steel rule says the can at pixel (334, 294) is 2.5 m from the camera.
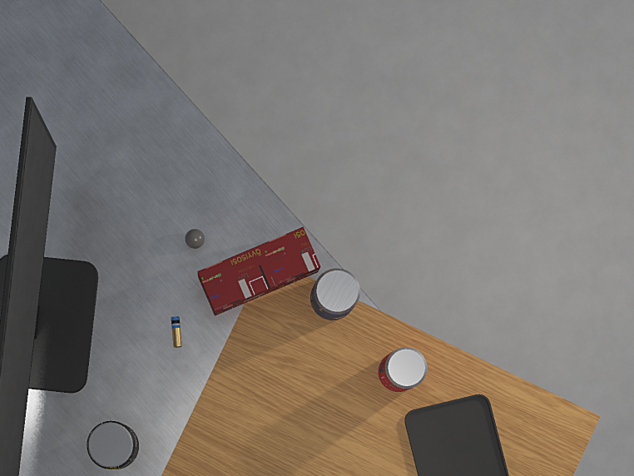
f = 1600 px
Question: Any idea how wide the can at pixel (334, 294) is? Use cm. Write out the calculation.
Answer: Depth = 250.0 cm, as given
Edges: (314, 284), (355, 304)
Size in pixels = √((355 - 314)² + (304 - 284)²) = 46 px
Real size = depth × size in pixels / focal length = 250.0 × 46 / 1600 = 7.2 cm
